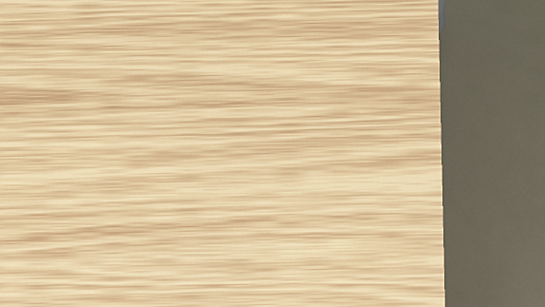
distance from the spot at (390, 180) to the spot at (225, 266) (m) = 0.05
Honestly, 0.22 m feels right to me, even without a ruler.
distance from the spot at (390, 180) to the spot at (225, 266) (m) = 0.05
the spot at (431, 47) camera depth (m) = 1.24
